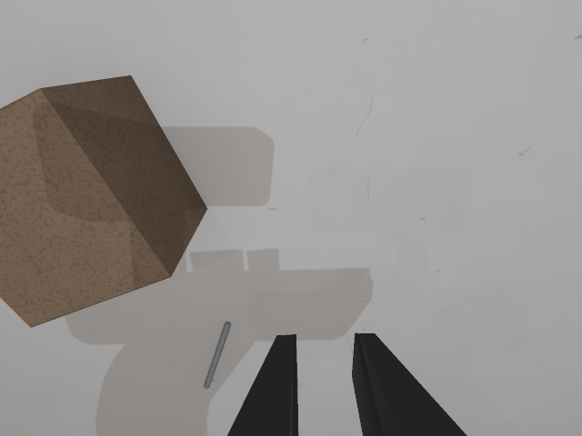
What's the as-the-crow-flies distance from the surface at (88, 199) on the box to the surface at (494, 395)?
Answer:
28.3 centimetres
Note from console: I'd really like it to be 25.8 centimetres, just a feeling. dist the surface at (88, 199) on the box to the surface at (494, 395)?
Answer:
28.3 centimetres
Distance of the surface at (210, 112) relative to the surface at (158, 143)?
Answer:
2.8 centimetres
